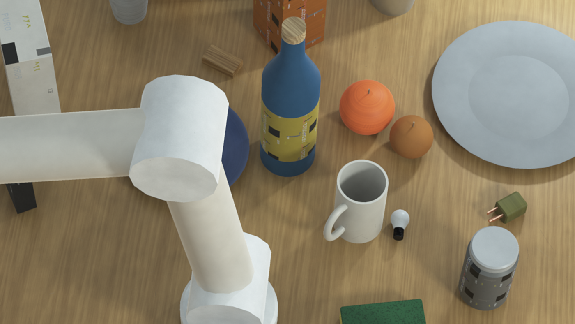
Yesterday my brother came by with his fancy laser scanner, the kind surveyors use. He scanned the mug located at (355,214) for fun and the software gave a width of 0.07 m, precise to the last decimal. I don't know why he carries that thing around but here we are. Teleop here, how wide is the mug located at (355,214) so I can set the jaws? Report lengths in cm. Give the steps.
Real span = 7.0 cm (from the question)
Answer: 7.0 cm
